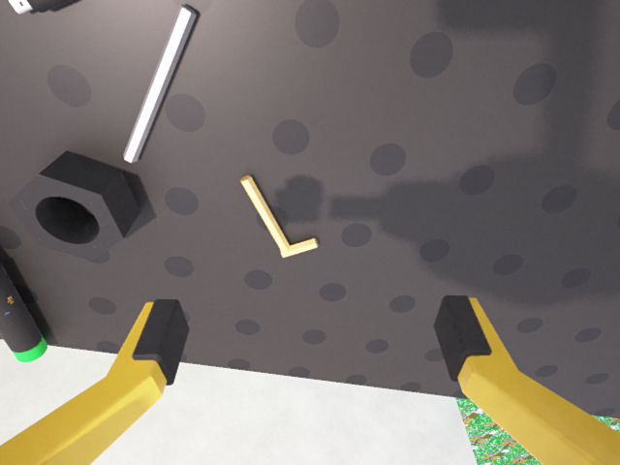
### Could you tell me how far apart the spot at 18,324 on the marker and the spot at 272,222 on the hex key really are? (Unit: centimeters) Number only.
15.8

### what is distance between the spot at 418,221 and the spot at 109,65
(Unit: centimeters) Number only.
14.4

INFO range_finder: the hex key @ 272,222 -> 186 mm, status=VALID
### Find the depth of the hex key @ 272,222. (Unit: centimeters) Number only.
18.6

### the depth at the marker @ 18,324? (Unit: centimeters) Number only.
22

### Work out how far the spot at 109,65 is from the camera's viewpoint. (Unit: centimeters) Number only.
14.4

